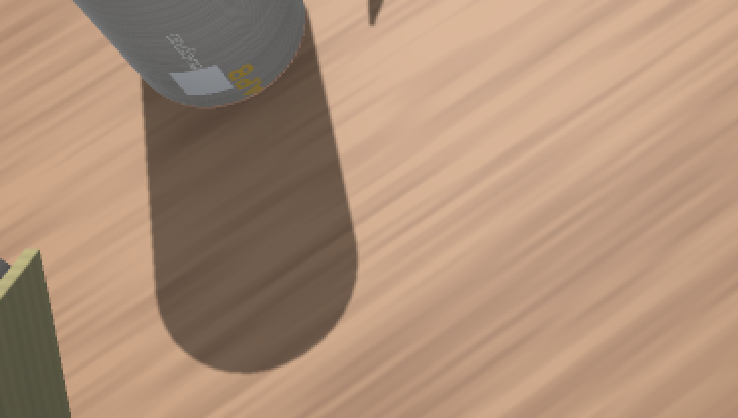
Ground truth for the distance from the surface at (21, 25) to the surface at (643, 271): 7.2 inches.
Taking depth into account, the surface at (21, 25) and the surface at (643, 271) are 7.2 inches apart.
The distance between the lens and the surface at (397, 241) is 11.3 inches.
